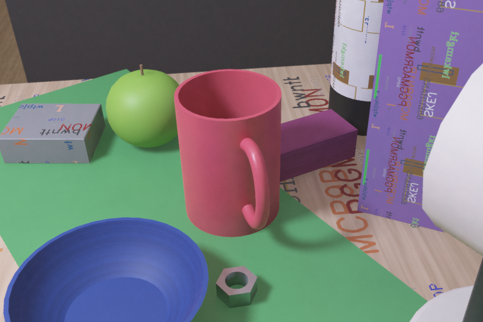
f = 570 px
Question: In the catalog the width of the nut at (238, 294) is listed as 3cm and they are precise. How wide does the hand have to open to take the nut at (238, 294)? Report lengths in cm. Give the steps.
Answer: Physical span ~ 3.0 cm (given)
No estimate is needed, so the answer is 3.0 cm.
